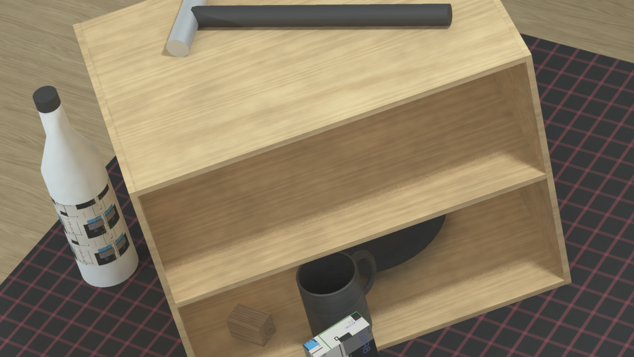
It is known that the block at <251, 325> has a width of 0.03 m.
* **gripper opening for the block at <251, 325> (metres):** 0.03
